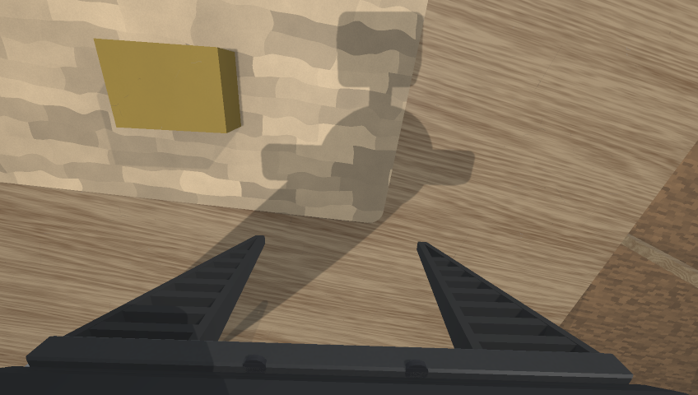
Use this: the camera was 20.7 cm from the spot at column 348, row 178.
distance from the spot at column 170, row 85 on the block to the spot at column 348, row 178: 12.2 cm
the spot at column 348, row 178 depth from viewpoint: 20.7 cm
